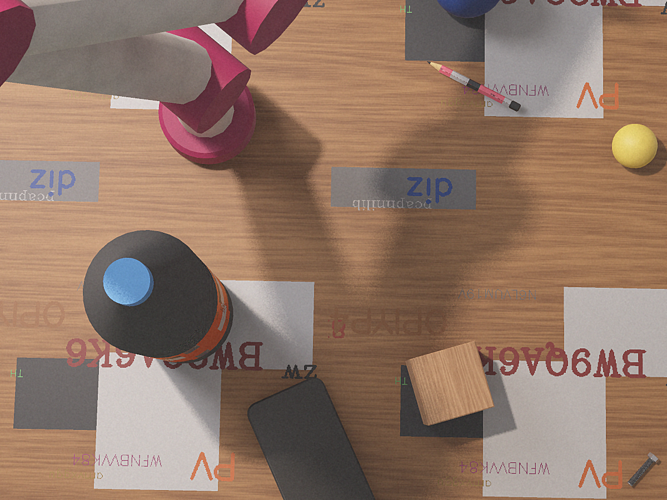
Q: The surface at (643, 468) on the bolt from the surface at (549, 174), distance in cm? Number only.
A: 27.5
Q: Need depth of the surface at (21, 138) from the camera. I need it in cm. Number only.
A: 109.2
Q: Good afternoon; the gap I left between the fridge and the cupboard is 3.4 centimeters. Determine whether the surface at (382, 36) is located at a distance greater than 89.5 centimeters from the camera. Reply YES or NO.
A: YES
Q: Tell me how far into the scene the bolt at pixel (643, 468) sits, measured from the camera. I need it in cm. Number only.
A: 105.2
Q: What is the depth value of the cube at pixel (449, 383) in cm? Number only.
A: 100.9
